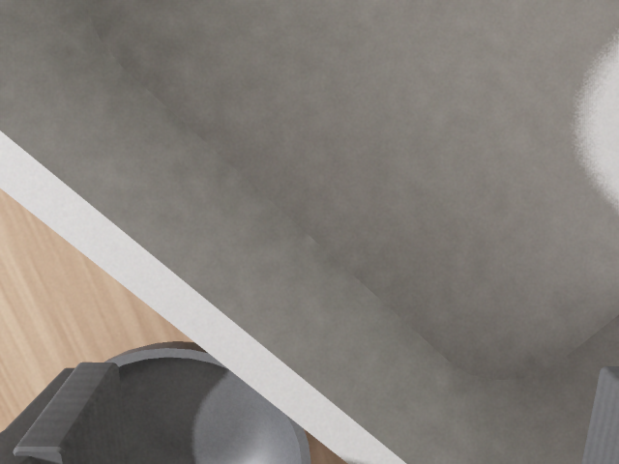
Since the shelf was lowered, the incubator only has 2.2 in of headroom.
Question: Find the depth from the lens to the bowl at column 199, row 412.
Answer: Approximately 7.5 in

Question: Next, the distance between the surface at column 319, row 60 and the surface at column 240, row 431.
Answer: Approximately 5.1 in

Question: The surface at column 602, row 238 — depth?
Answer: Approximately 6.7 in

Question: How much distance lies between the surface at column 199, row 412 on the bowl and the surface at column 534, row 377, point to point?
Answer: Approximately 4.6 in

